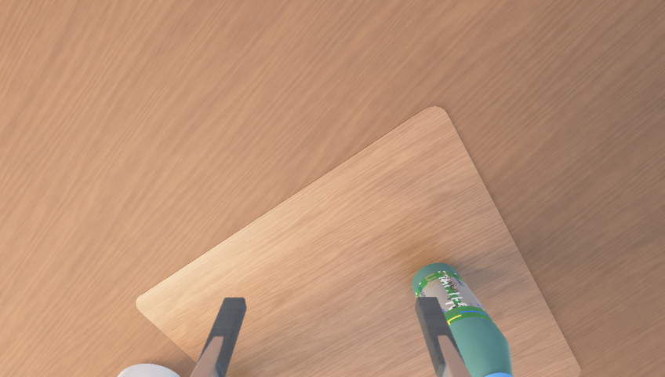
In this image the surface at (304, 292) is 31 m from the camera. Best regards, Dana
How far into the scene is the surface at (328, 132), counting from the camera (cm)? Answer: 25.4 cm
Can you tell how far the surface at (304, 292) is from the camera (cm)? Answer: I think there's been a mix-up: it looks like 30.6 cm, not 31 m.
